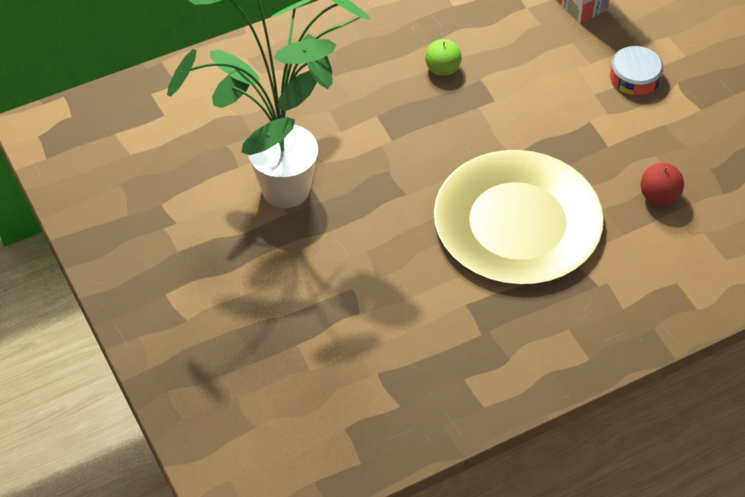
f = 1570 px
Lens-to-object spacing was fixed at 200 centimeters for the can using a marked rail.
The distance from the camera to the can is 200 centimeters.
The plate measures 20 centimeters across.
